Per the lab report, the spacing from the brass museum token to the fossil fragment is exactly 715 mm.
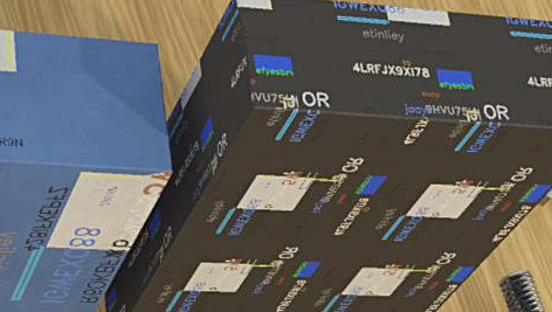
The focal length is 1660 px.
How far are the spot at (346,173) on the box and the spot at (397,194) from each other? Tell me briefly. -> About 35 mm.
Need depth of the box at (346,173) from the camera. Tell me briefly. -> Looks like 722 mm.
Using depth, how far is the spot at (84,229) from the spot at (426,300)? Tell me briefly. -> Somewhere around 205 mm.
